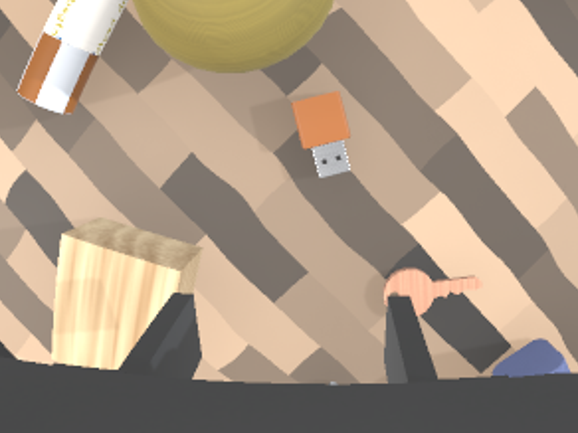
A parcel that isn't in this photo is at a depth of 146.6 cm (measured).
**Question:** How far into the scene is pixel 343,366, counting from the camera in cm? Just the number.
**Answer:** 19.1

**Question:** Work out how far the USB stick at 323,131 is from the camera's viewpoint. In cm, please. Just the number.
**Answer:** 16.7

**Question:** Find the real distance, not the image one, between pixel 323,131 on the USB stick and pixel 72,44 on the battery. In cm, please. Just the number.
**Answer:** 10

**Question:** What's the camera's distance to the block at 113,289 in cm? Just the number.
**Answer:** 15.4

